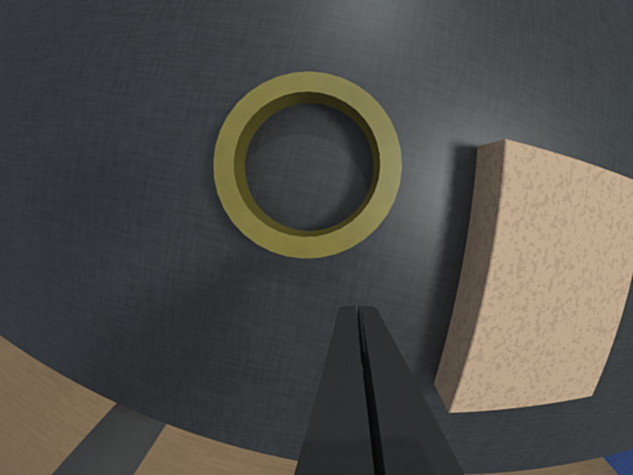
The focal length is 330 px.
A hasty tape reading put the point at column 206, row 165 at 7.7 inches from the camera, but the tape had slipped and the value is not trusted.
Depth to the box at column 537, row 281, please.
About 6.2 inches.
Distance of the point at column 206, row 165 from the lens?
About 7.4 inches.
